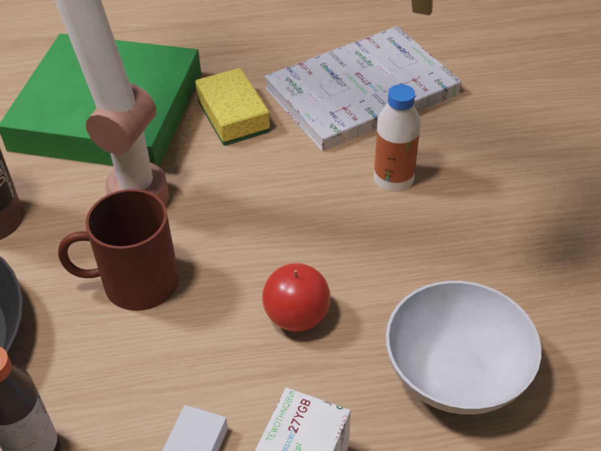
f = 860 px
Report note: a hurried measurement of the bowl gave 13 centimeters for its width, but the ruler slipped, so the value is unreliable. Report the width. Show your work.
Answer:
Depth ≈ 82.8 cm
Edge pixels: (387, 347), (541, 347)
Apparent size = 541 - 387 = 154 px
Physical size = depth * apparent size / focal length = 82.8 * 154 / 860 = 14.8 cm
